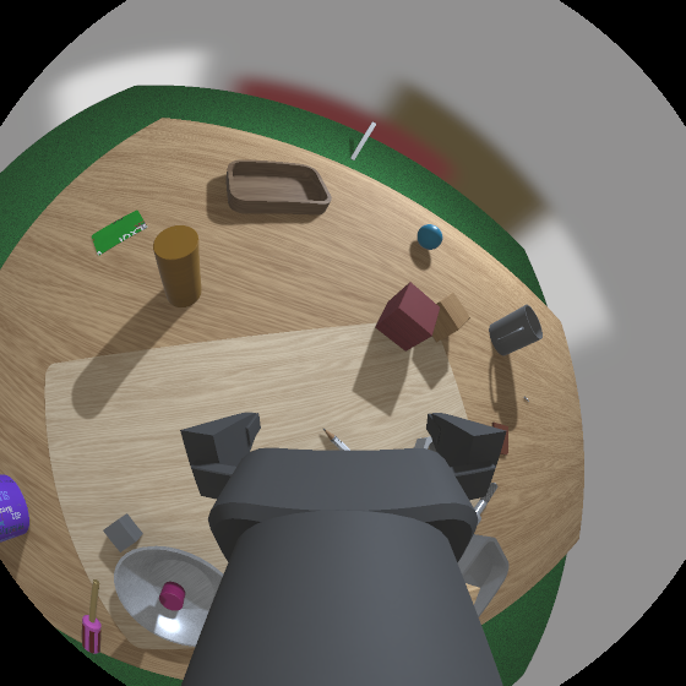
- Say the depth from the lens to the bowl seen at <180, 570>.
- 141 millimeters
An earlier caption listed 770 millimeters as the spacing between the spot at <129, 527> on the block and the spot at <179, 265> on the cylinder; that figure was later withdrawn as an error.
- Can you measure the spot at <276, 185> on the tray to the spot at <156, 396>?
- 399 millimeters
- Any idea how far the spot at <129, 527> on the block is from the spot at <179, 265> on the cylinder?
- 259 millimeters
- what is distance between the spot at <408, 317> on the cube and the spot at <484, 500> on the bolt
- 321 millimeters
